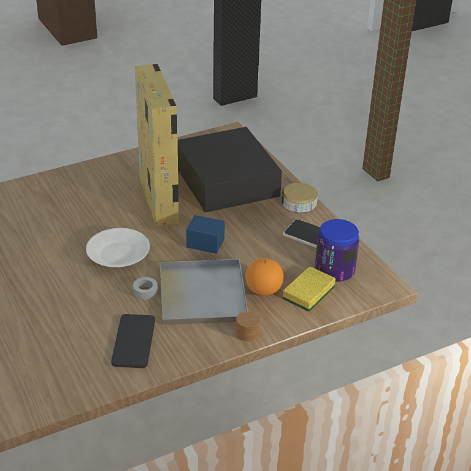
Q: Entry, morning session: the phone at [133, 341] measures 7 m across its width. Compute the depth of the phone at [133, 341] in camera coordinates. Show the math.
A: 7 m can't be right, so I'll go by the picture.
Actual size: about 6.9 cm
Opposite edges: (116, 338), (150, 344)
Apparent size = sqrt((150 - 116)^2 + (344 - 338)^2) = 35 px
Focal length: about 930 px
Depth = focal length * actual size / apparent size = 930 * 6.9 / 35 = 183.3 cm
